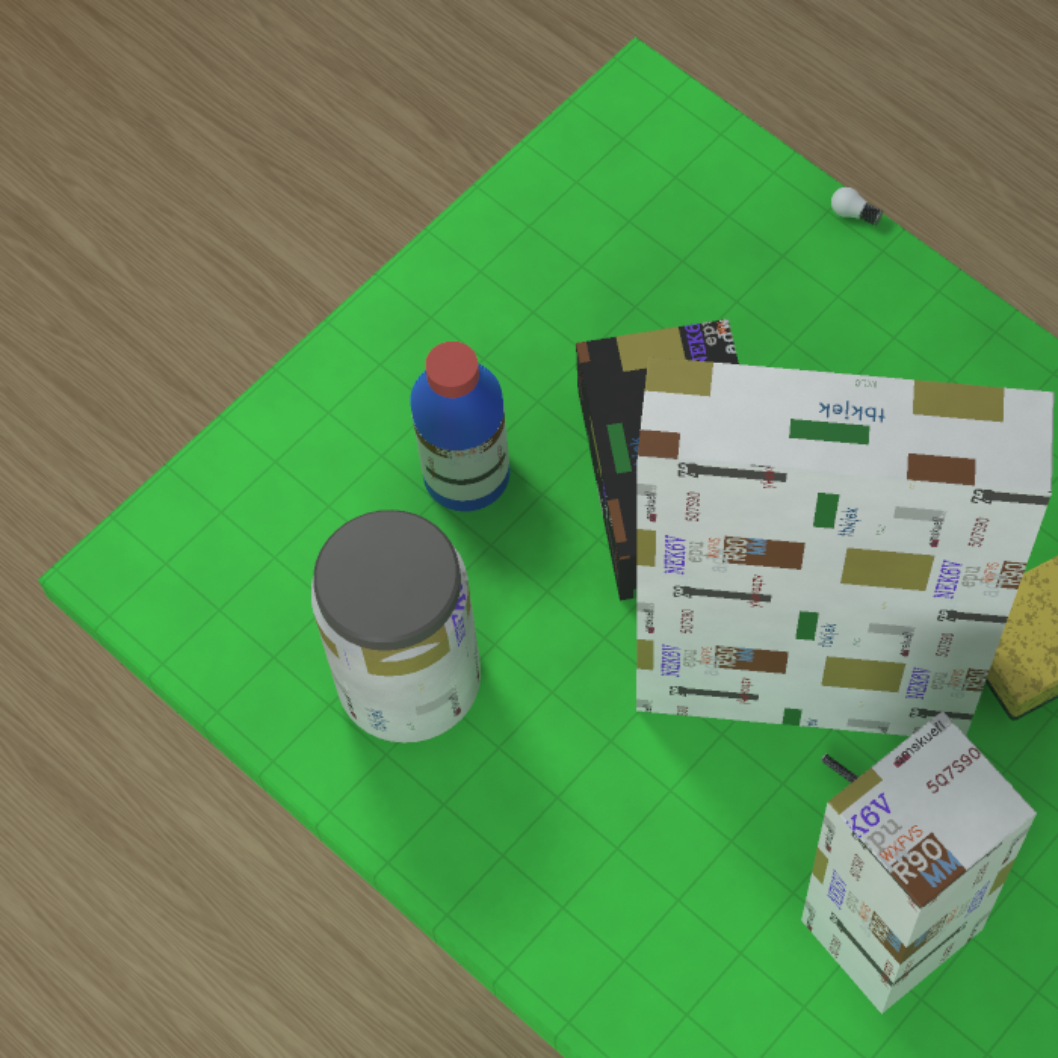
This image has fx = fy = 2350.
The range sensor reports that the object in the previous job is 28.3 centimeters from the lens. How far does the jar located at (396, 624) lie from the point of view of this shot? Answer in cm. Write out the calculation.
Real span ≈ 8.1 cm
Edge pixels: (323, 644), (470, 608)
Apparent span = sqrt((470 - 323)^2 + (644 - 608)^2) = 151 px
Distance from the camera = focal length * real span / apparent span = 2350 * 8.1 / 151 = 126.1 cm
